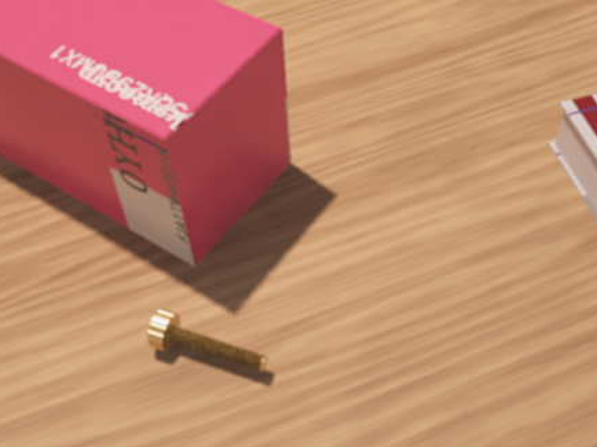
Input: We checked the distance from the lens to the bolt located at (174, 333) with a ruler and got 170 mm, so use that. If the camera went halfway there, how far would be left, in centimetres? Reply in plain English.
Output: That would be 8.5 cm.
